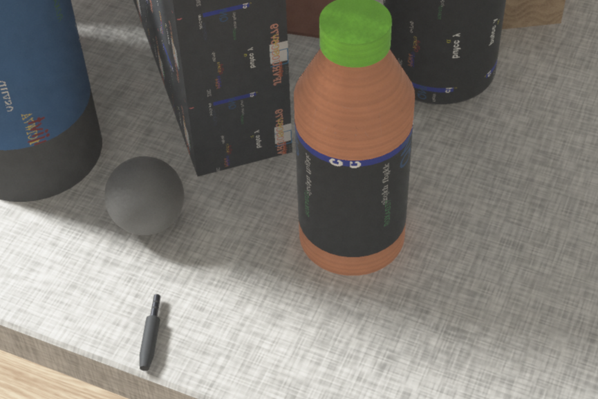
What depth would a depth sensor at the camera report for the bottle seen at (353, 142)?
48.5 centimeters.
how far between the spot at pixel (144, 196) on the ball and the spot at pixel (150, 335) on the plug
6.8 centimeters.
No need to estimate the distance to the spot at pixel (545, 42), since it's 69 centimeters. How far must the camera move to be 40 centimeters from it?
29 centimeters.
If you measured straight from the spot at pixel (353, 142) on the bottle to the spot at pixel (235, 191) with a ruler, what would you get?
13.1 centimeters.
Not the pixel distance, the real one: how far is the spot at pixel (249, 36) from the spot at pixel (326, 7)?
7.9 centimeters.
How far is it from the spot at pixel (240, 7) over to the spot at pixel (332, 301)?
15.3 centimeters.
